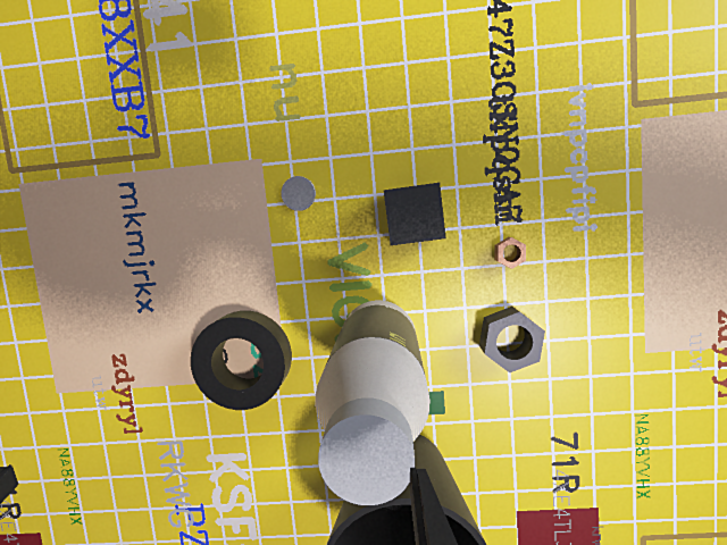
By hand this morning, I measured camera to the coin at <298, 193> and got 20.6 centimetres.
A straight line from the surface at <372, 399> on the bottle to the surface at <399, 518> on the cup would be 13.6 centimetres long.
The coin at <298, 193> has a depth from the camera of 20.6 centimetres.
